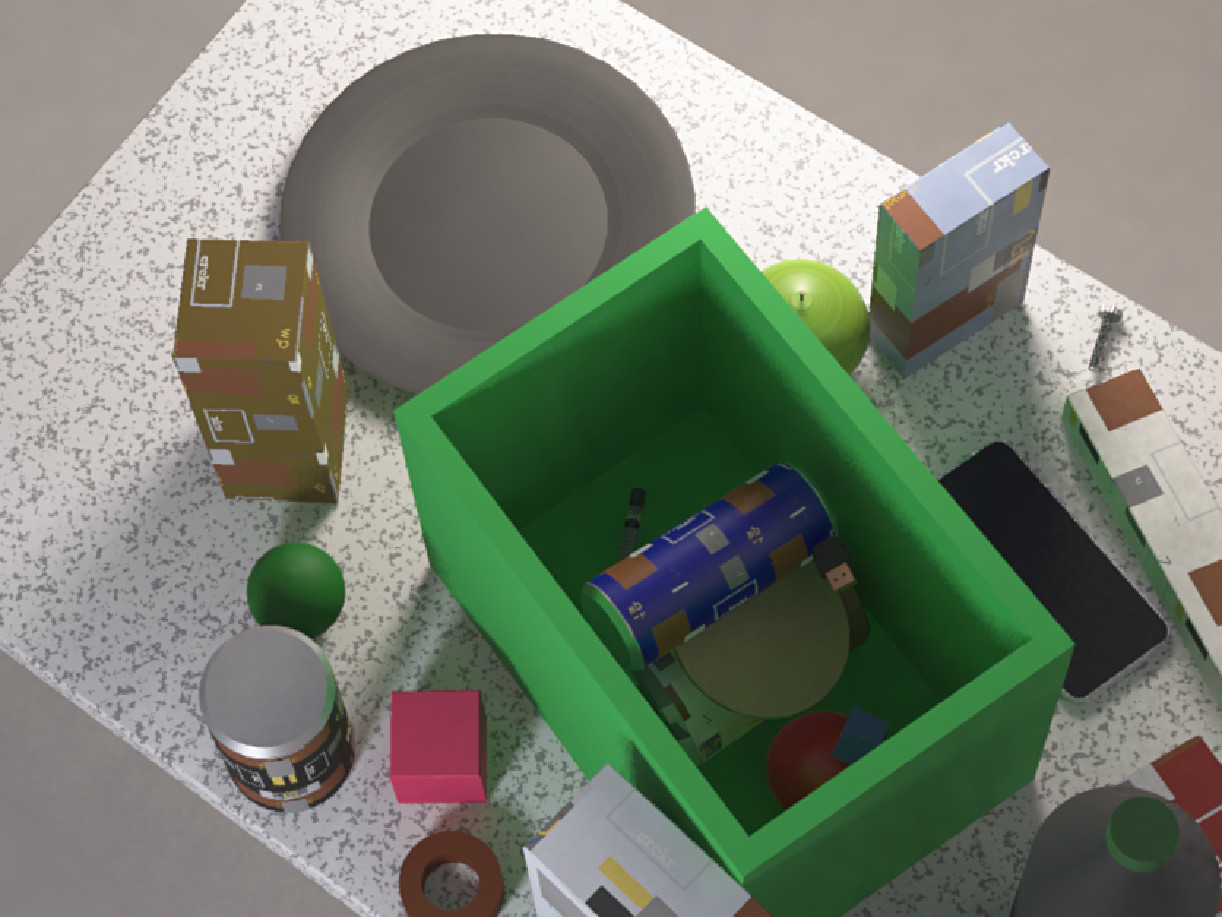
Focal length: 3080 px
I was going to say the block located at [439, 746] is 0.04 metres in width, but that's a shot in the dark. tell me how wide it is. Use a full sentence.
For the block located at [439, 746], the width is 0.05 metres.

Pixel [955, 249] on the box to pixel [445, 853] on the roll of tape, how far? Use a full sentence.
Taking depth into account, pixel [955, 249] on the box and pixel [445, 853] on the roll of tape are 0.43 metres apart.

